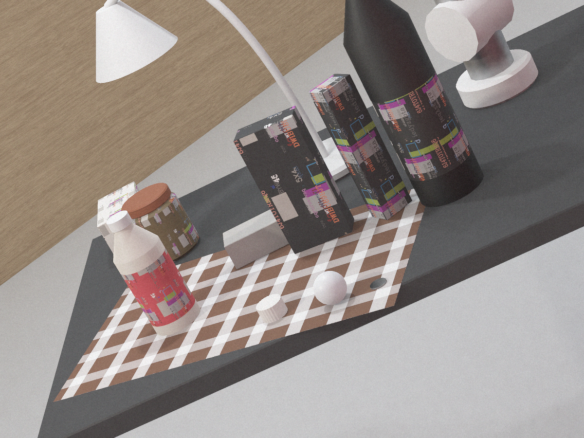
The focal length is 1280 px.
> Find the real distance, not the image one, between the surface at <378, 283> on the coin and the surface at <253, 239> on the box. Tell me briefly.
Just about 0.28 meters.
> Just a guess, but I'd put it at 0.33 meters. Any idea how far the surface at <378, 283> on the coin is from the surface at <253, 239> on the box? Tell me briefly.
Somewhere around 0.28 meters.
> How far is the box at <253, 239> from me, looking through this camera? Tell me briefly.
Maybe 1.73 meters.
